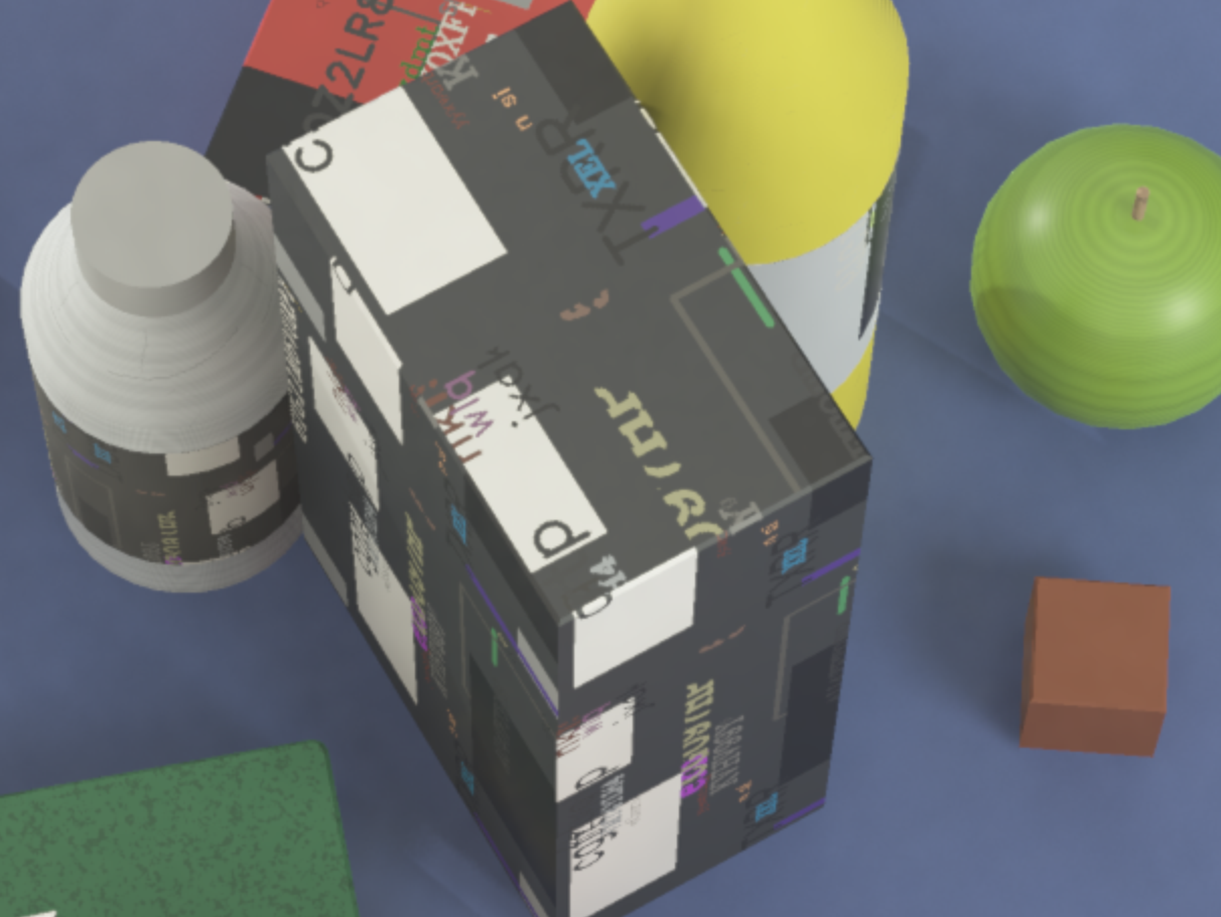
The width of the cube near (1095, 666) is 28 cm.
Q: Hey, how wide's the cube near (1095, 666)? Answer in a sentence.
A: About 28 millimeters, going by the photo. Is 28 cm a typo?
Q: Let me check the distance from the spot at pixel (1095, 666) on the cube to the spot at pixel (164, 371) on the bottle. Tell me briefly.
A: roughly 193 millimeters
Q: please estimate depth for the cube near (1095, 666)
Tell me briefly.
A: Roughly 1075 millimeters.
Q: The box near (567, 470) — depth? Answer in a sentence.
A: It's about 932 millimeters away.
